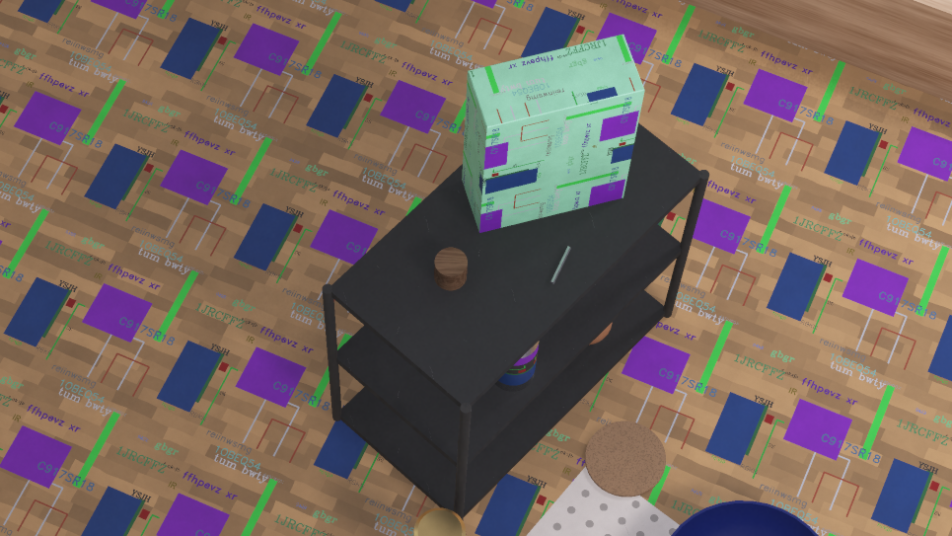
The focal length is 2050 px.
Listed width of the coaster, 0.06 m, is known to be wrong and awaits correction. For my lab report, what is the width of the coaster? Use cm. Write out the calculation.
Depth ≈ 224.3 cm
Endpoints: (585, 459), (665, 459)
Apparent size = 665 - 585 = 80 px
Real size = depth × apparent size / focal length = 224.3 × 80 / 2050 = 8.8 cm
